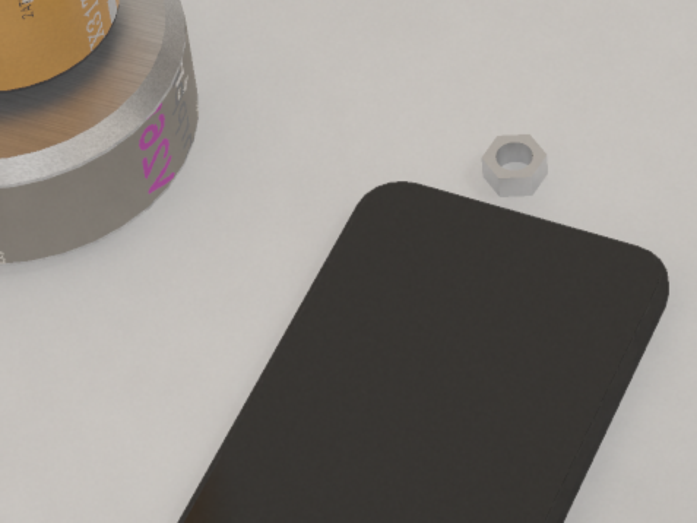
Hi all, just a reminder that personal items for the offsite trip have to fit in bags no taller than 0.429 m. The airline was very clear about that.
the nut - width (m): 0.014
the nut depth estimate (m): 0.741
